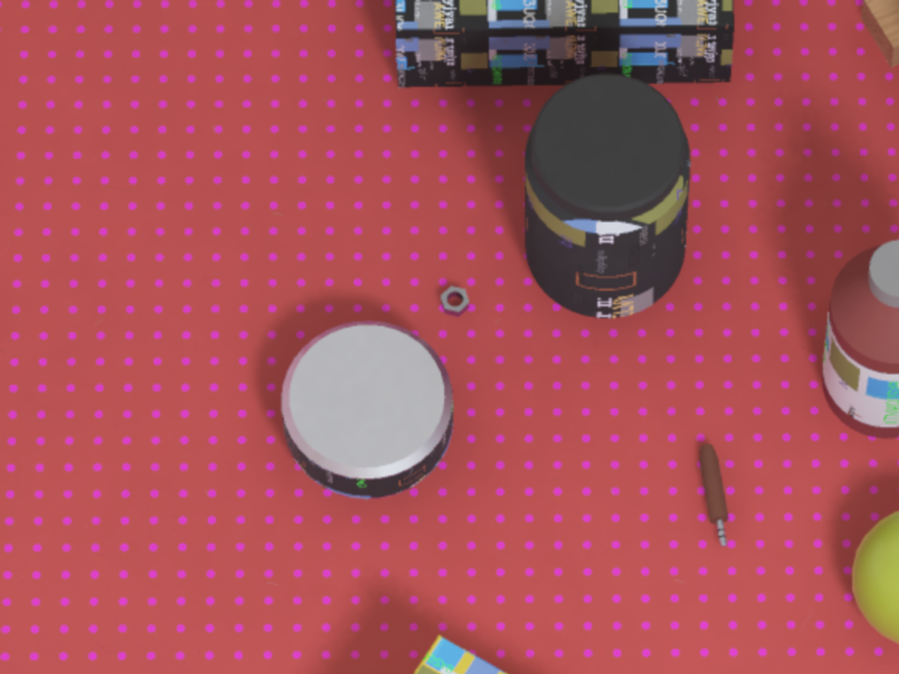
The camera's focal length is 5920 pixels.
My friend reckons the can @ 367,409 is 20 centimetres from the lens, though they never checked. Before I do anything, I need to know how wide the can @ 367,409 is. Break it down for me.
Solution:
Distance ≈ 293.4 cm
Opposite edges: (283, 409), (452, 409)
Size in pixels = 452 − 283 = 169 px
Physical size = distance × size in pixels ÷ focal length = 293.4 × 169 ÷ 5920 = 8.4 cm
